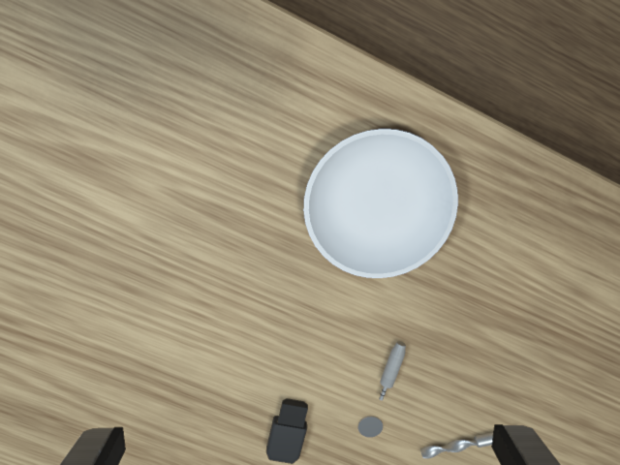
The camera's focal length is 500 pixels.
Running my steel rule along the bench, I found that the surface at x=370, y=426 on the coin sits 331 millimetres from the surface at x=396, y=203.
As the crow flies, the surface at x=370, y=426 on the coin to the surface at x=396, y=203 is 331 millimetres.
